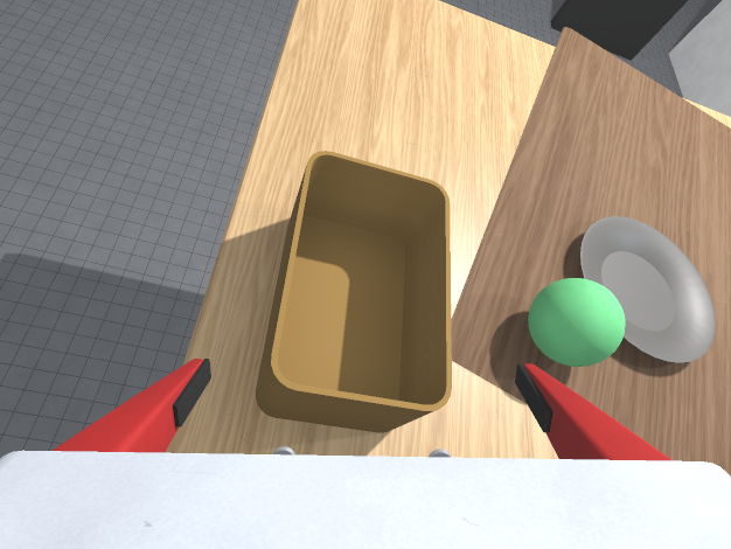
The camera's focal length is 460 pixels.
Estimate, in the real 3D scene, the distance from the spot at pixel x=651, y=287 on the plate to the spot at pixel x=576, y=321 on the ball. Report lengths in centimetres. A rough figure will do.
17

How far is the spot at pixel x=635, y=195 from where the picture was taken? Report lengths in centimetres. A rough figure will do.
50

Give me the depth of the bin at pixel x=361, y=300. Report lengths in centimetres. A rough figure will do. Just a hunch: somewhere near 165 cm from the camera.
34

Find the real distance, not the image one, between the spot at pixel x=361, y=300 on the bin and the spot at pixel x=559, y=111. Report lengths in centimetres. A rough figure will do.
36

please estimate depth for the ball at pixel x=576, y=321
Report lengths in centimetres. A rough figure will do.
32

